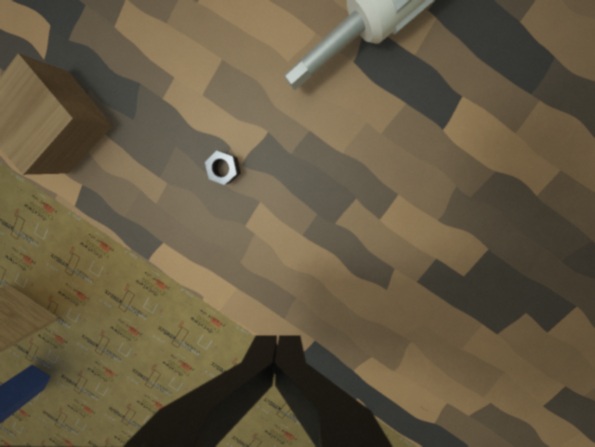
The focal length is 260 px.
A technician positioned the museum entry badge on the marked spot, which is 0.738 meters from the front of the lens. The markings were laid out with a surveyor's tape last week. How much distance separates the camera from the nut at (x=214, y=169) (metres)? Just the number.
0.148
